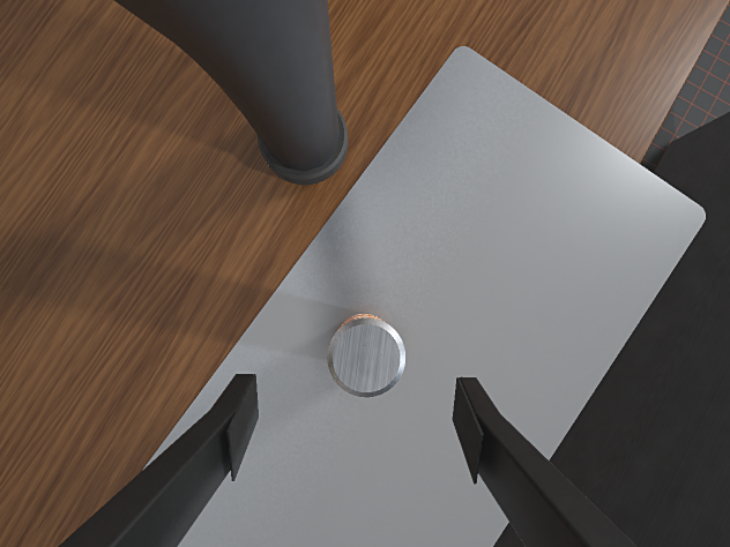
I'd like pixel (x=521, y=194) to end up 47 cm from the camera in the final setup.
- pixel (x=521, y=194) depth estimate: 41 cm.
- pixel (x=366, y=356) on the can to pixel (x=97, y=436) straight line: 31 cm.
